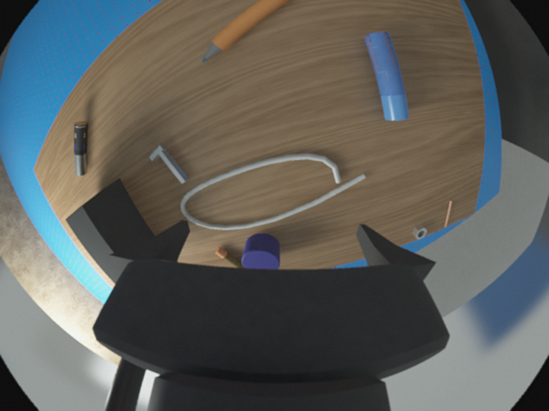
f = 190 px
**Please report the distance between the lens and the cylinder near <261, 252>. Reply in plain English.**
About 17.6cm.

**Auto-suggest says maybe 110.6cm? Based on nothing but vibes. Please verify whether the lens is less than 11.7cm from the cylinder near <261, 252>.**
No.

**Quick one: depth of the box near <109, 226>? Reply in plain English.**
About 14.4cm from the camera.

